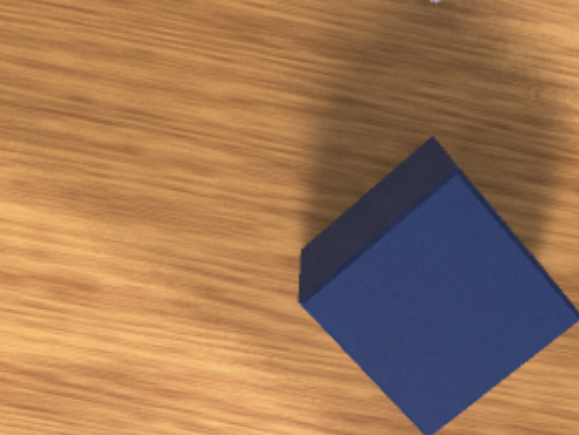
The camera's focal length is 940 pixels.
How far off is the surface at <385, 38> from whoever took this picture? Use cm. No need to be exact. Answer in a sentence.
The depth is 23cm.
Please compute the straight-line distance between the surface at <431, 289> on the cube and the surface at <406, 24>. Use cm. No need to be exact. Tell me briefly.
Roughly 7cm in a straight line.
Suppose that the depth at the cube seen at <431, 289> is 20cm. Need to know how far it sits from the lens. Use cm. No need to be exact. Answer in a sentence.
The camera is 20cm from the cube seen at <431, 289>.
